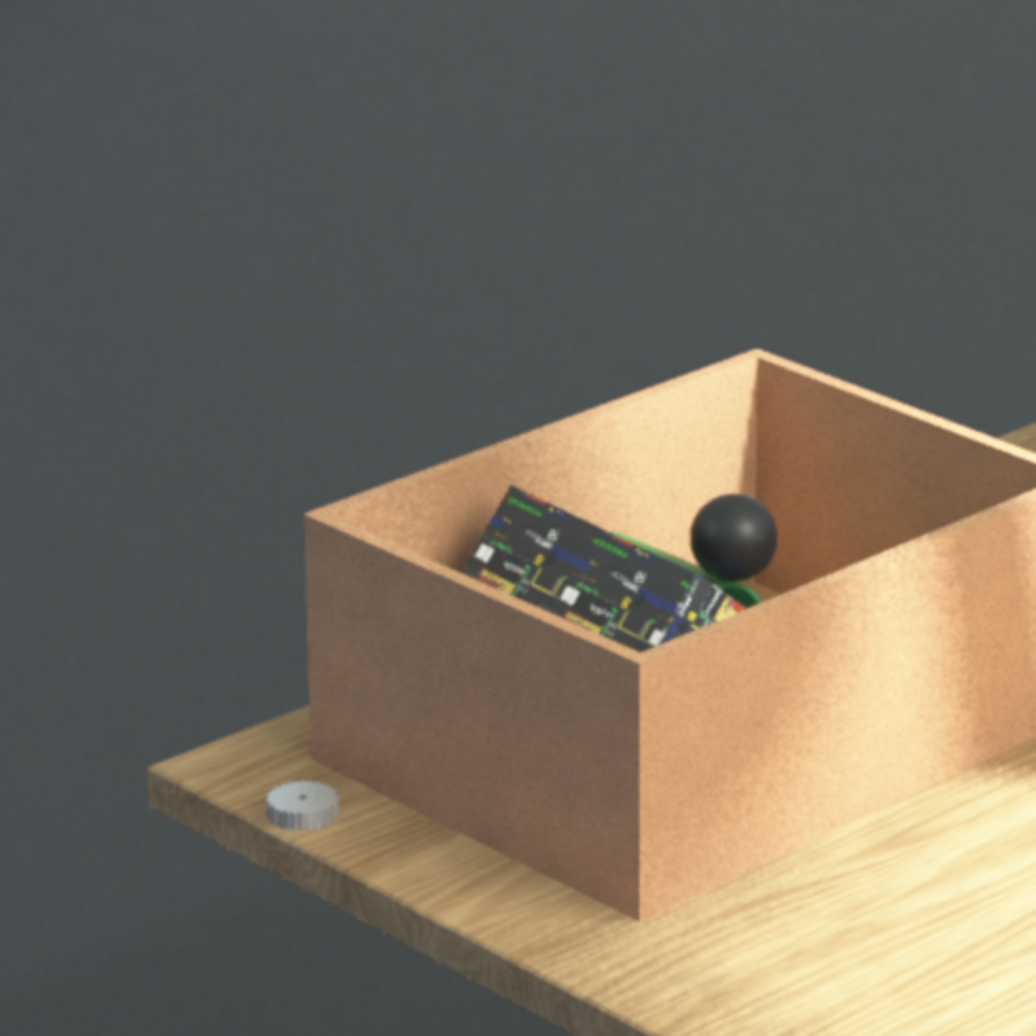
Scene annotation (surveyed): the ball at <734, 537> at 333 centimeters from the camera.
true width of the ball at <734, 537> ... 6 centimeters
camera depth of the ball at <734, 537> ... 333 centimeters
